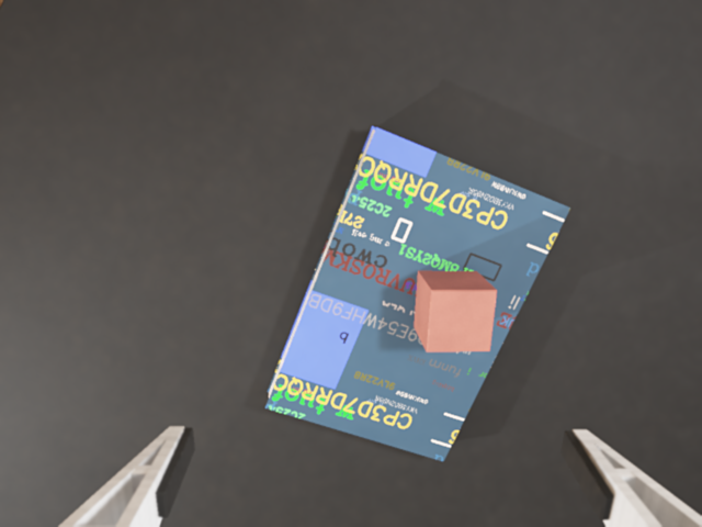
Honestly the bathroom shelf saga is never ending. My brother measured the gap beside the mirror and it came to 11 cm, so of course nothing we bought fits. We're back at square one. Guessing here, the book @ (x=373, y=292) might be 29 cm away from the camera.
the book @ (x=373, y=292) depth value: 43.3 cm
